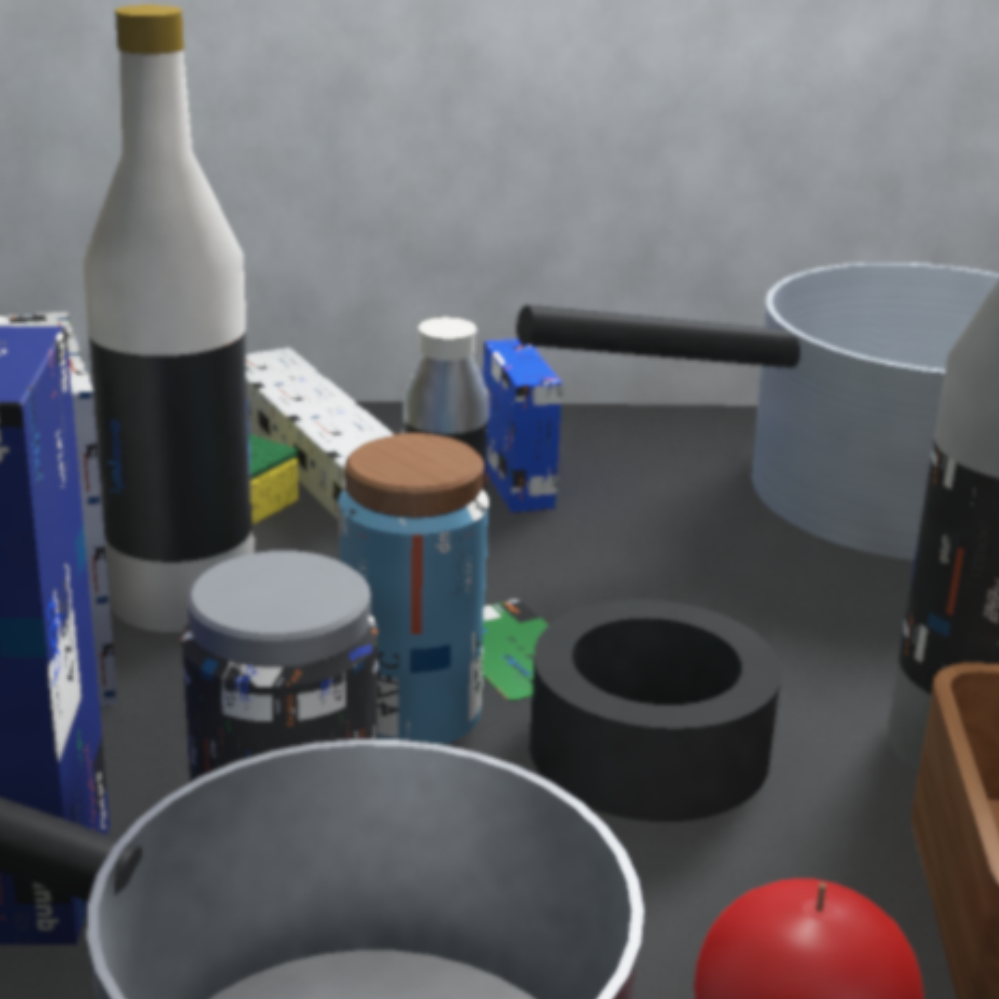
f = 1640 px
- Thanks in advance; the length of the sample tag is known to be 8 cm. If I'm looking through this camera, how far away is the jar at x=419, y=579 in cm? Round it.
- 70 cm.
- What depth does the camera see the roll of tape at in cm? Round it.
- 69 cm.
